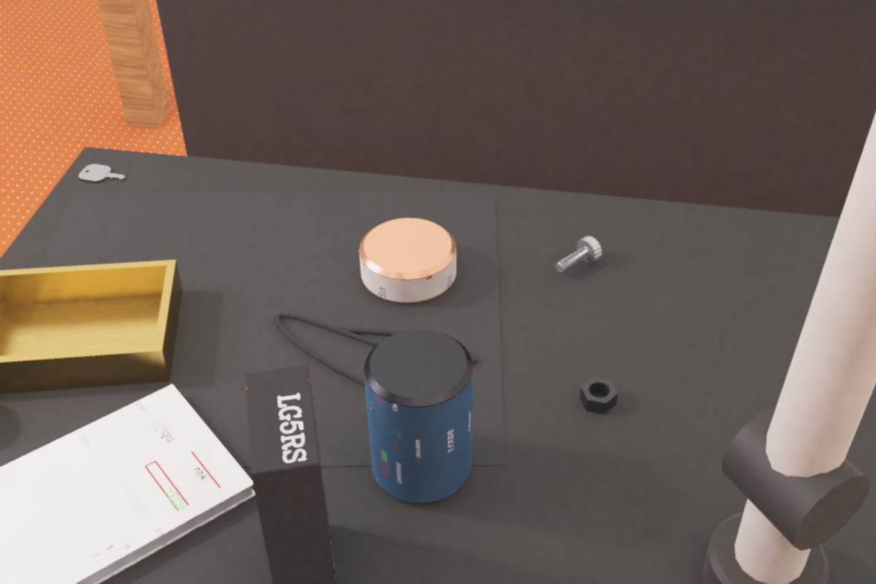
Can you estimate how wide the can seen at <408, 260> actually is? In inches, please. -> Approx. 3.2 inches
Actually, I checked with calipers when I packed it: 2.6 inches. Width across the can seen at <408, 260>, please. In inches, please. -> 2.6 inches
